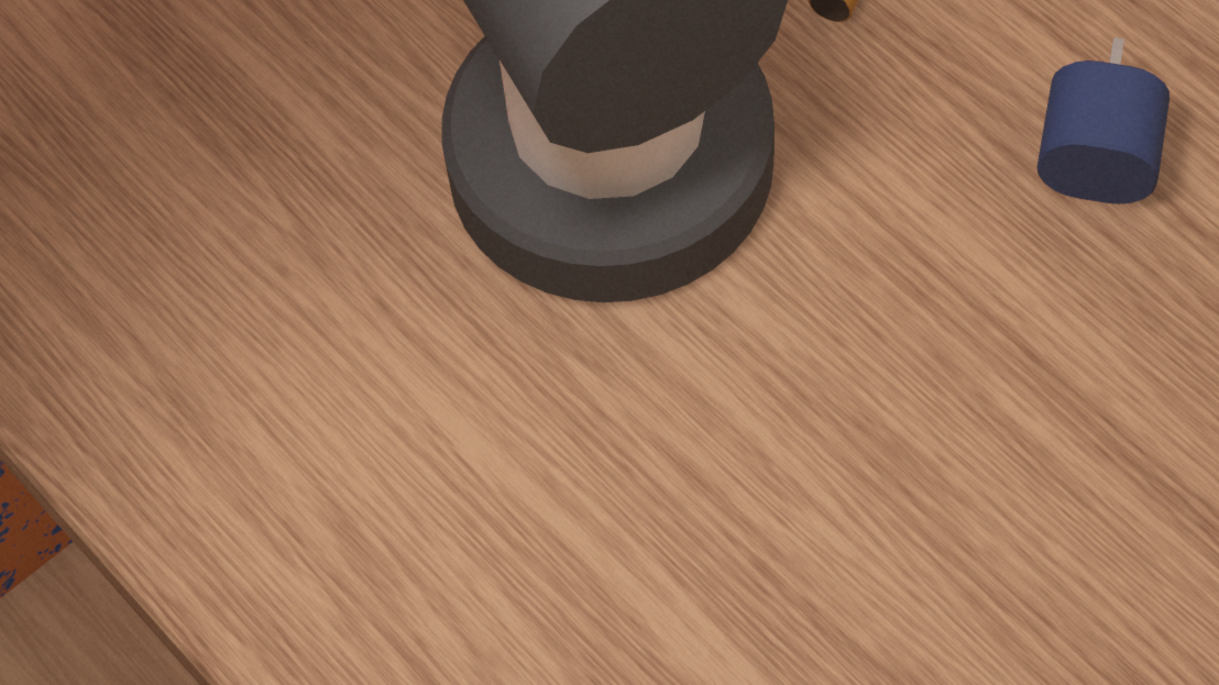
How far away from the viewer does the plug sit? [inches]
approximately 38.6 inches
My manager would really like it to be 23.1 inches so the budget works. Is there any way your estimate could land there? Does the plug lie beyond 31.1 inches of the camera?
yes
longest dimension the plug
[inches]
approximately 2.5 inches
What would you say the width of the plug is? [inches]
approximately 1.7 inches
